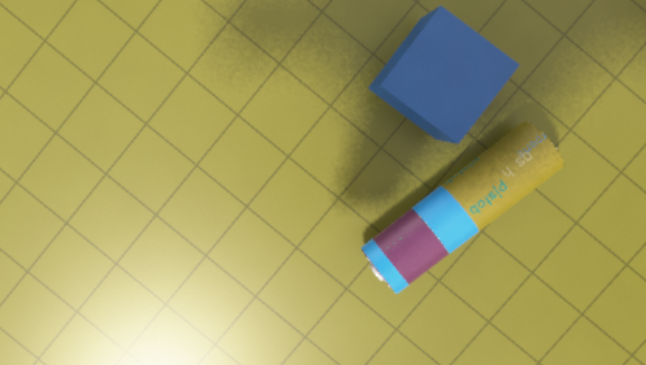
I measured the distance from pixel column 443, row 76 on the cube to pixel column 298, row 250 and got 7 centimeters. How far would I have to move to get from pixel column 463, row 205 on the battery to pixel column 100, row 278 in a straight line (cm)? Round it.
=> around 11 centimeters
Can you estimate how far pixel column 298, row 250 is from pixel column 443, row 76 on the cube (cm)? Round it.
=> 7 centimeters
